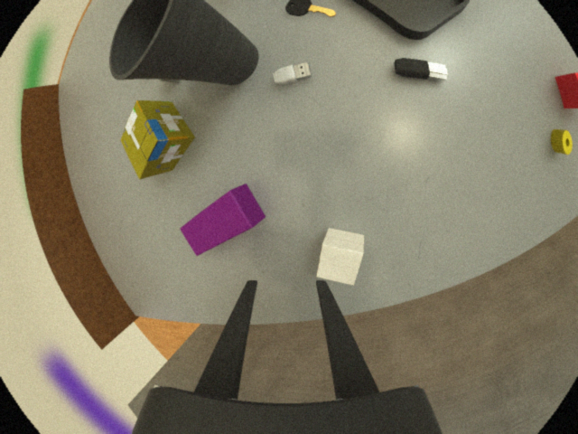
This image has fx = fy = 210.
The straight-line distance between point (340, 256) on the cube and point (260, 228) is 8.7 cm.
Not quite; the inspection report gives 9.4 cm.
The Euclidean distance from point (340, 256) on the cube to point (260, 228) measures 9.4 cm.
